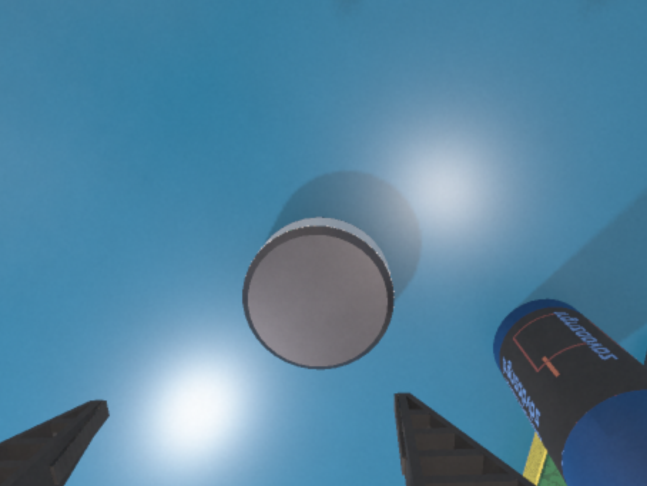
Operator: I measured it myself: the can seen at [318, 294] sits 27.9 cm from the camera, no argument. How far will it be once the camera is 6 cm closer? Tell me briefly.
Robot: Going by the figure you gave, it's 21.9 cm.
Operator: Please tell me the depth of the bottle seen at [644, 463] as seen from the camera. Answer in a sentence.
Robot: Seen from the camera, the bottle seen at [644, 463] lies at a depth of 16.8 cm.
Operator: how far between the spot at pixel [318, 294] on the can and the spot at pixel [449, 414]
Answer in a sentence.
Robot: Between the spot at pixel [318, 294] on the can and the spot at pixel [449, 414], the distance is 13.2 cm.
